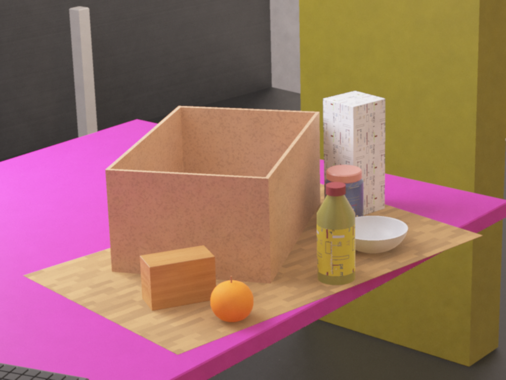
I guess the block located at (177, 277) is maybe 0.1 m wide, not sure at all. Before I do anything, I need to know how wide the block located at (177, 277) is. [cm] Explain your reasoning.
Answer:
Depth ≈ 194.9 cm
Edges: (141, 283), (215, 272)
Size in pixels = √((215 − 141)² + (283 − 272)²) = 75 px
Focal length ≈ 1310 px
True size = depth × size in pixels ÷ focal length = 194.9 × 75 ÷ 1310 = 11.2 cm
